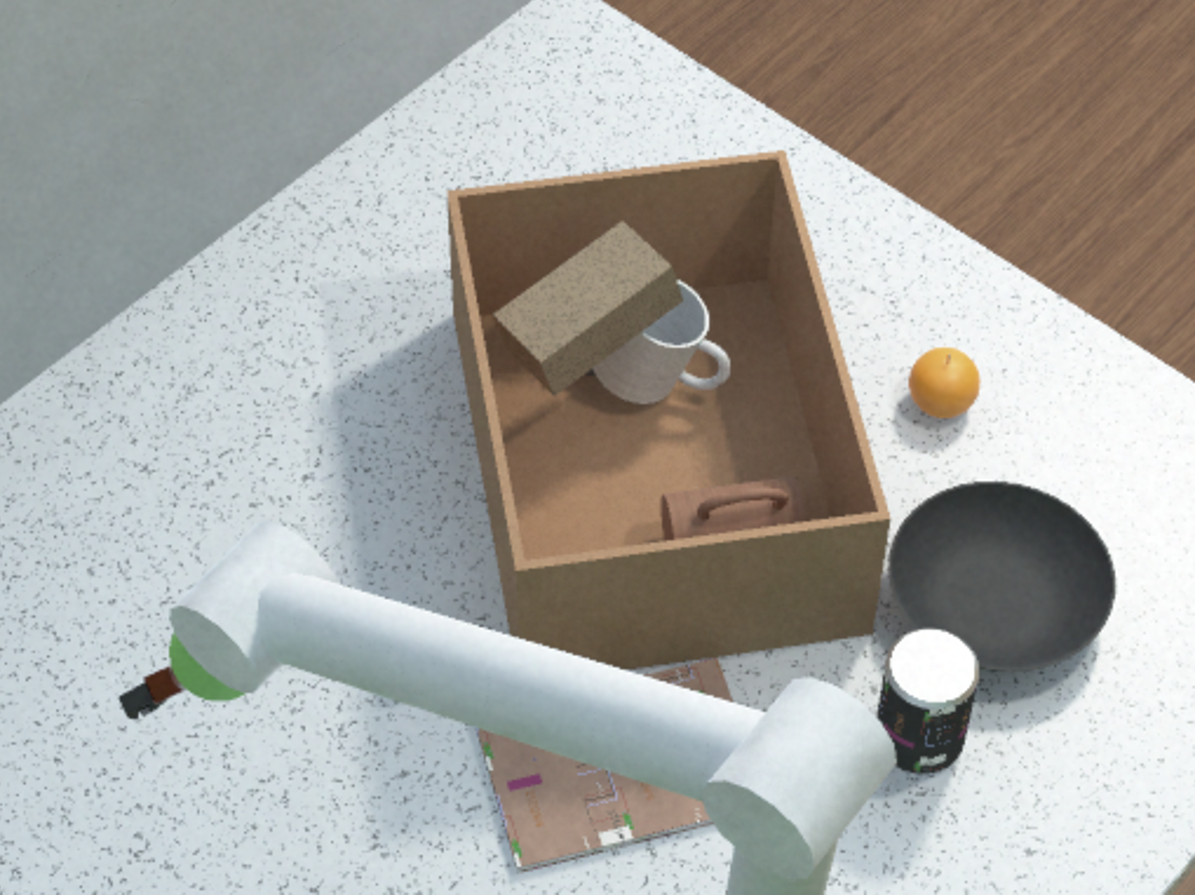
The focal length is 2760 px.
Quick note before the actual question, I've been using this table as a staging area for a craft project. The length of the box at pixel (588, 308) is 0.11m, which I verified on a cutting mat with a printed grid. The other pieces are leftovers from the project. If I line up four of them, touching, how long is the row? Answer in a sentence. Going by the figure you gave, it's 0.44m.
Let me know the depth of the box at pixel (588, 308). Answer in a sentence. That's 1.75m.
